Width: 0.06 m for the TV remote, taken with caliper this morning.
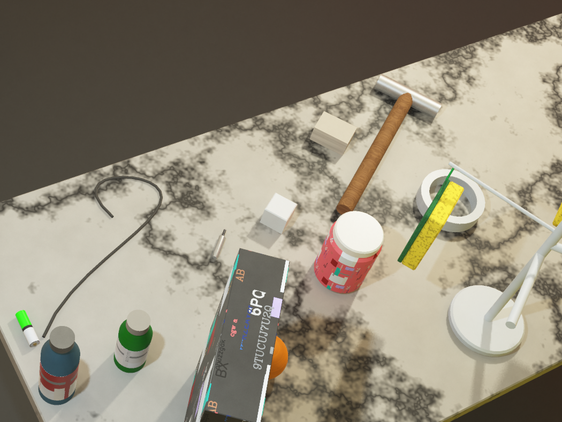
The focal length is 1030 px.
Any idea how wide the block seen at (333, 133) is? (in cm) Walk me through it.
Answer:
Distance: about 160.9 cm
Edges: (315, 124), (350, 141)
Size in the image = sqrt((350 - 315)^2 + (141 - 124)^2) = 39 px
Real size = distance * size in the image / focal length = 160.9 * 39 / 1030 = 6.1 cm
